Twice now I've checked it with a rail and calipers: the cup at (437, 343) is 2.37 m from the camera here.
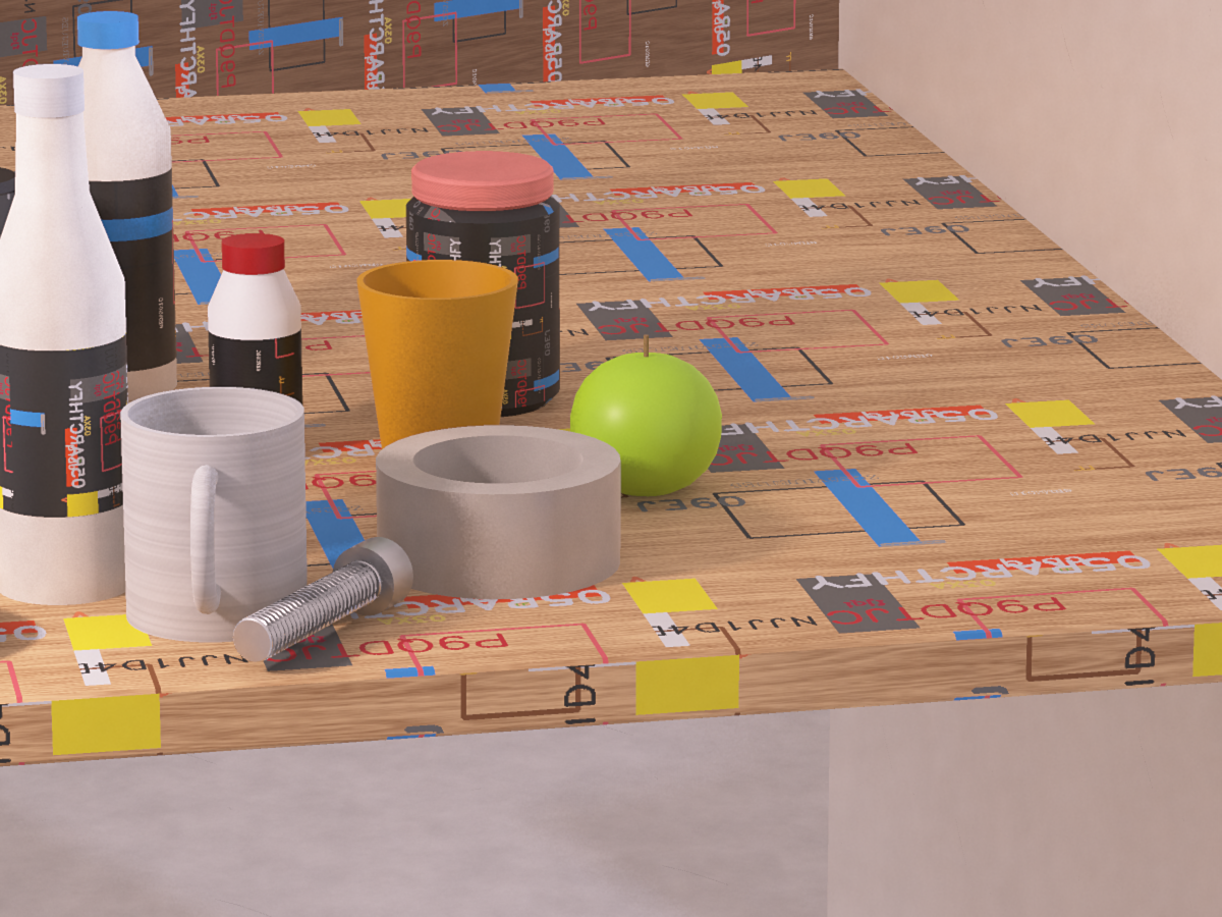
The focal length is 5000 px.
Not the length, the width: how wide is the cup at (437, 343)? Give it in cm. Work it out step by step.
Depth = 237.0 cm (as stated)
Edge pixels: (369, 358), (509, 338)
Apparent size = sqrt((509 - 369)**2 + (358 - 338)**2) = 141 px
Real size = depth * apparent size / focal length = 237.0 * 141 / 5000 = 6.7 cm
